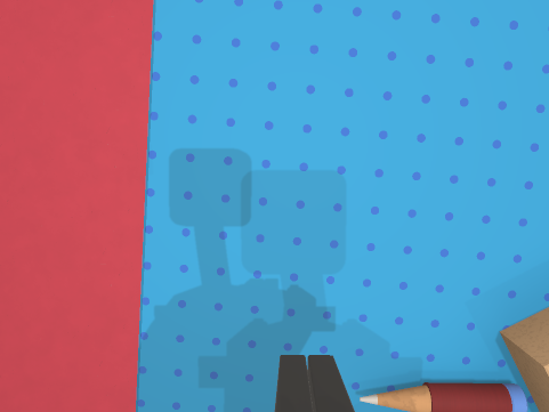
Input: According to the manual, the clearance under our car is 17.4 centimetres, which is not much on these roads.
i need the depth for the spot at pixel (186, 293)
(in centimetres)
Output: 25.1 centimetres
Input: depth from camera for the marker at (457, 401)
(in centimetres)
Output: 23.9 centimetres
